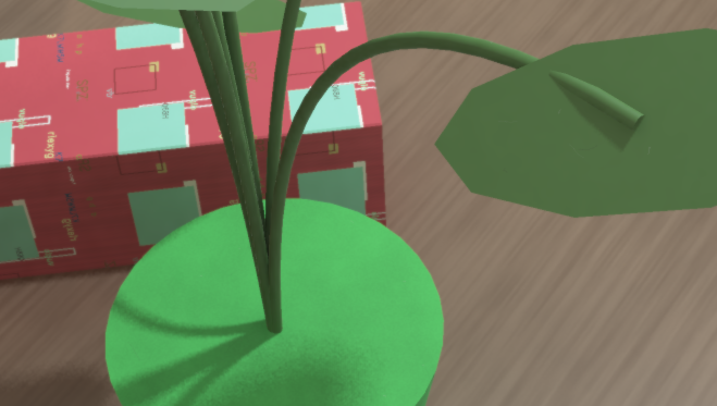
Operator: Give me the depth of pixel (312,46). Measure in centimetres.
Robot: 66.6
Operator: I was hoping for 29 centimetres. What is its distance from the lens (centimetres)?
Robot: 66.6
